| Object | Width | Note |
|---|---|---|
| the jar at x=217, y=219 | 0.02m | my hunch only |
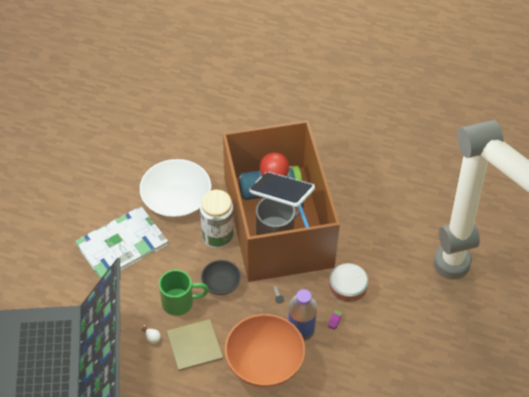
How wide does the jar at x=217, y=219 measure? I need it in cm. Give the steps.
Depth: about 231.0 cm
Endpoints: (201, 220), (232, 218)
Size in pixels = sqrt((232 - 201)^2 + (220 - 218)^2) = 31 px
Focal length: about 1040 px
True size = depth * size in pixels / focal length = 231.0 * 31 / 1040 = 6.9 cm
